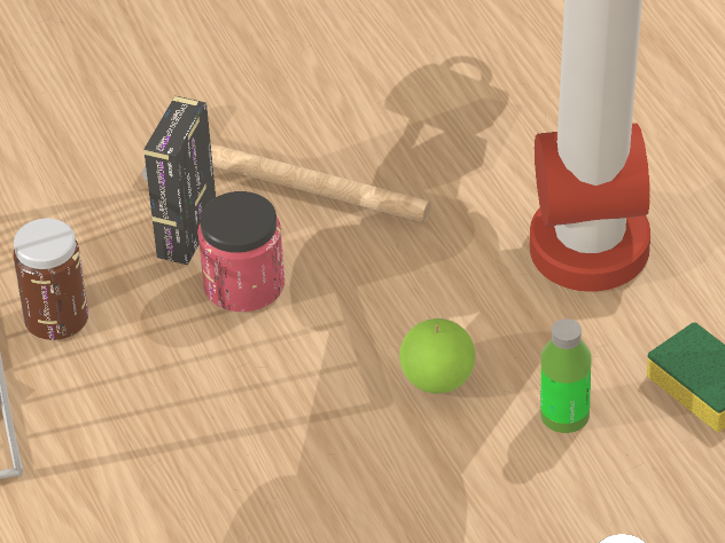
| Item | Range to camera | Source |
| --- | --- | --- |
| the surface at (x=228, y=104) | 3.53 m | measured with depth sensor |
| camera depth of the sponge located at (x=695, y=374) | 3.17 m |
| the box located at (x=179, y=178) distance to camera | 3.26 m |
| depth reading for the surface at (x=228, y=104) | 3.53 m |
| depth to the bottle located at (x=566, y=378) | 3.11 m |
